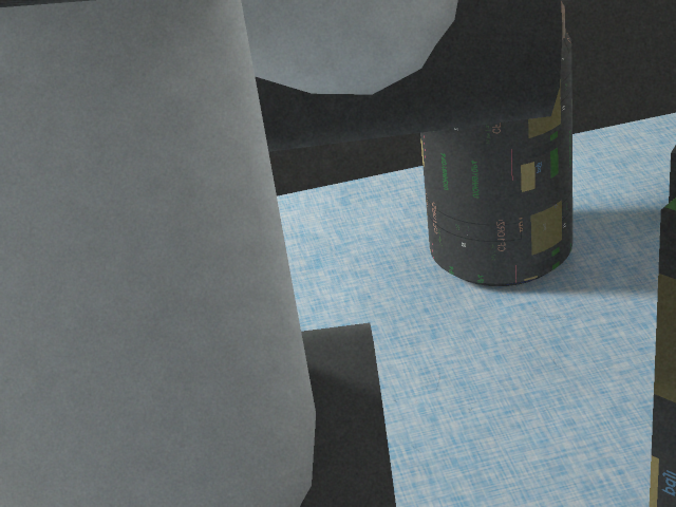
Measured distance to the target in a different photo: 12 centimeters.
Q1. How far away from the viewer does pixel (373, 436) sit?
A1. about 29.5 centimeters

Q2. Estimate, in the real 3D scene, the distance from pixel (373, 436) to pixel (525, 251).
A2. about 38.1 centimeters

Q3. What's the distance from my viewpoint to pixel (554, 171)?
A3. about 64.6 centimeters

